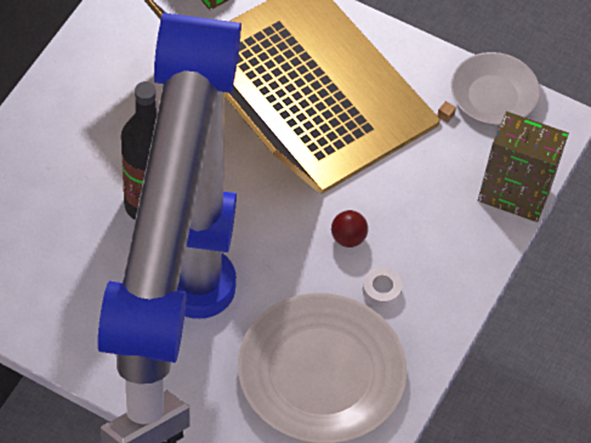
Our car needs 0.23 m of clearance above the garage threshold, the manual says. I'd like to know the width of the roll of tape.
I'd estimate 0.06 m.

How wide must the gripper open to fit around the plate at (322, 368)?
Roughly 0.25 m.

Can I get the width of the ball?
The ball: about 0.06 m.

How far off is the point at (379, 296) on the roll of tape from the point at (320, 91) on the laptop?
Close to 0.39 m.

